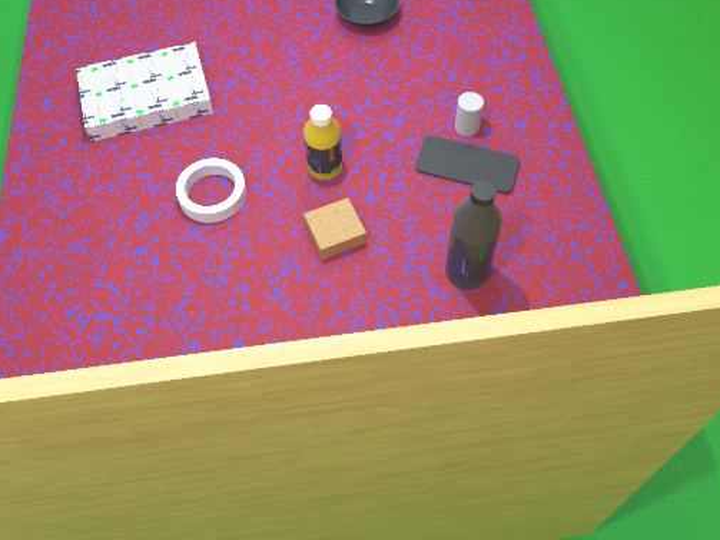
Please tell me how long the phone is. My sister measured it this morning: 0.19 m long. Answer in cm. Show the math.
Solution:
Physical span ~ 19.0 cm (as stated)
So the length is 19.0 cm.
